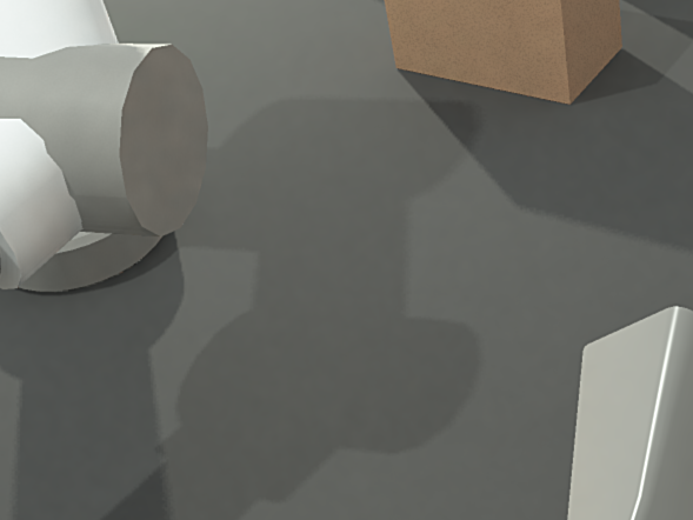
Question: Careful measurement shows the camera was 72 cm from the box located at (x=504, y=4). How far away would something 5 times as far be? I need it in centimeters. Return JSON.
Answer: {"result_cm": 360}

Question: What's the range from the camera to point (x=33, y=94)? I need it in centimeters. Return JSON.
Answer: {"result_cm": 50.7}

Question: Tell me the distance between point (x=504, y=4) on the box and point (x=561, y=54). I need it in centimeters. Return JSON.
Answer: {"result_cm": 3.9}

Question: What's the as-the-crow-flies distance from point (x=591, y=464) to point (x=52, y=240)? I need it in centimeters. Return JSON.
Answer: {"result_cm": 32.7}

